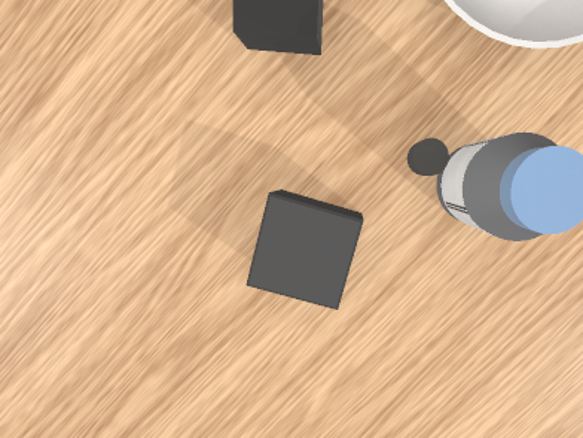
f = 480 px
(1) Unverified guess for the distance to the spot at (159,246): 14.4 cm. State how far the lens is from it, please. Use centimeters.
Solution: 28.7
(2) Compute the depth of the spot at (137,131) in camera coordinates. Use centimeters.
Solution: 28.2
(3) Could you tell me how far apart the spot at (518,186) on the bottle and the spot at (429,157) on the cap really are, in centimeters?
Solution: 8.5
